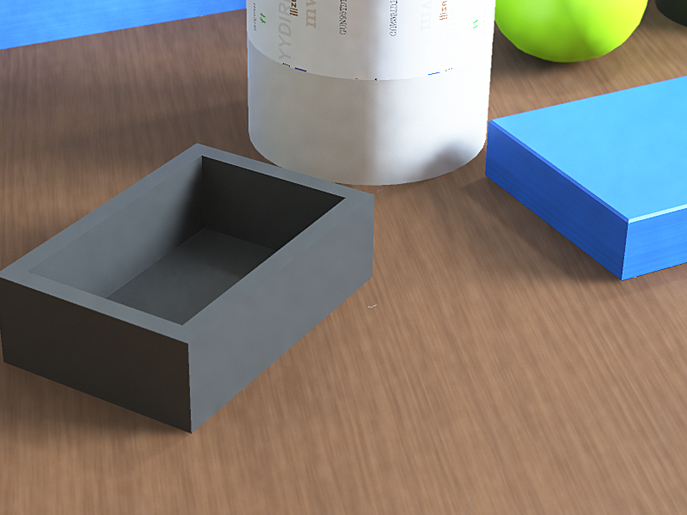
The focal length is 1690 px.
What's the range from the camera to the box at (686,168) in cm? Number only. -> 55.6
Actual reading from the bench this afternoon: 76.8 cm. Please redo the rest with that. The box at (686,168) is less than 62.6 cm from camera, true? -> No.
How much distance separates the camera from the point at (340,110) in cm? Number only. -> 79.7
